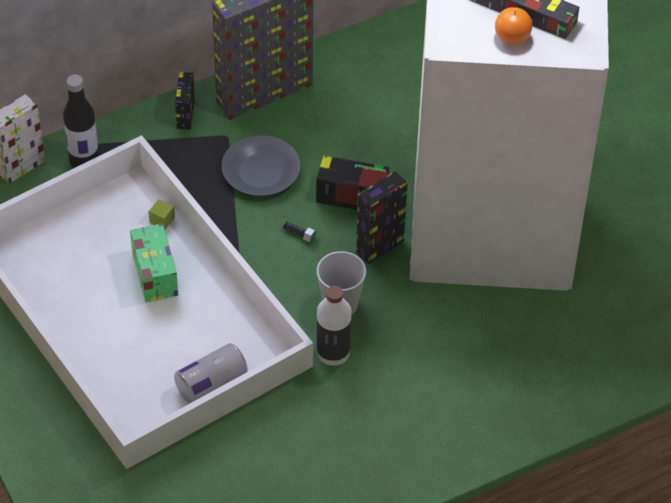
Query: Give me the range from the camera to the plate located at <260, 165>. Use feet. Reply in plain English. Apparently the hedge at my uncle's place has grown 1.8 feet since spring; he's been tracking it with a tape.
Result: Looks like 14 feet.
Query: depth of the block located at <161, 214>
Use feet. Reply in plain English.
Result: It's 13.6 feet away.
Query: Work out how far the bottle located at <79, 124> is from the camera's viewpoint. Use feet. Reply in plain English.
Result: The camera is 13.6 feet from the bottle located at <79, 124>.
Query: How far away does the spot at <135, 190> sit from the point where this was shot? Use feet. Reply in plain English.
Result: Close to 13.9 feet.
